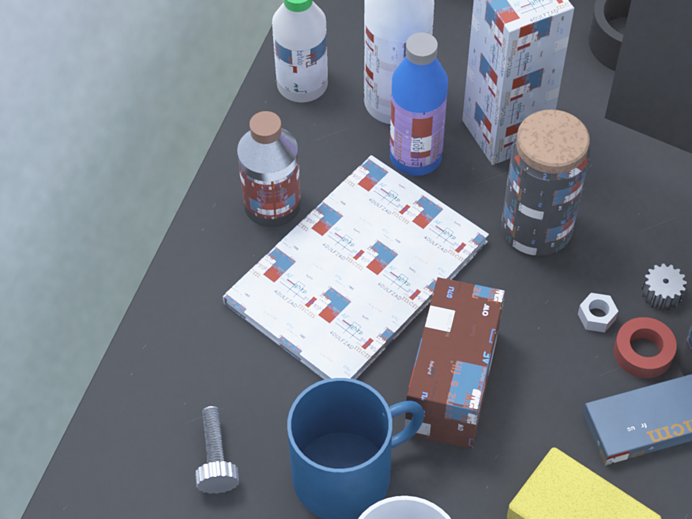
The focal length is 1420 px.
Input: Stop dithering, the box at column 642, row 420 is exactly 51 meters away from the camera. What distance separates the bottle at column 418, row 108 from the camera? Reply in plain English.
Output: It's roughly 1.4 meters from the lens.
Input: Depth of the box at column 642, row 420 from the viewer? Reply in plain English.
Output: About 1.3 meters, going by the photo. Is 51 meters a typo?
